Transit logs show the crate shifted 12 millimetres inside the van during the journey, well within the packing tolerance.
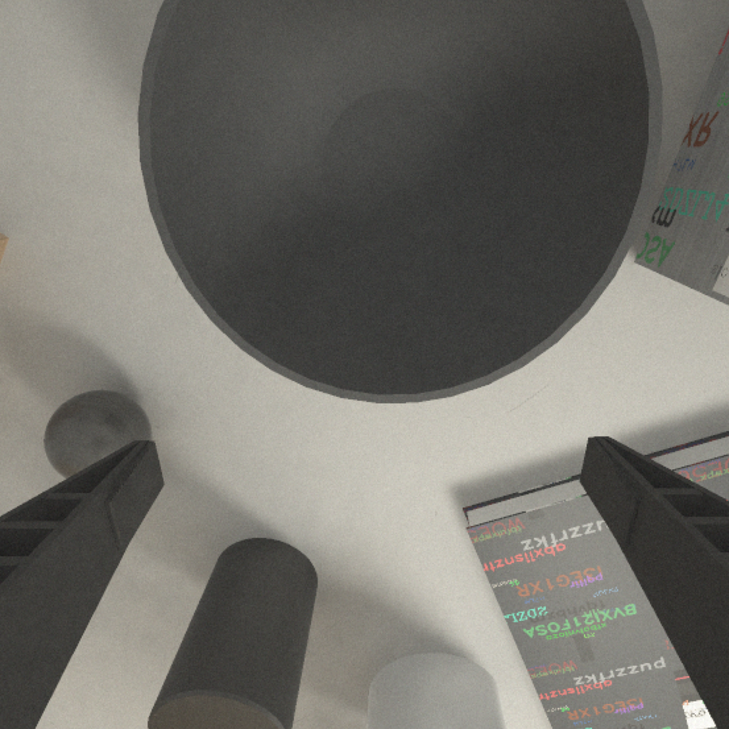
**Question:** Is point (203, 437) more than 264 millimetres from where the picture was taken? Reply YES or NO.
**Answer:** NO.

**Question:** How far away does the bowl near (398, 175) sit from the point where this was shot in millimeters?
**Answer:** 173 millimetres.

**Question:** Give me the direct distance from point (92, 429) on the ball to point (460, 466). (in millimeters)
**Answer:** 154 millimetres.

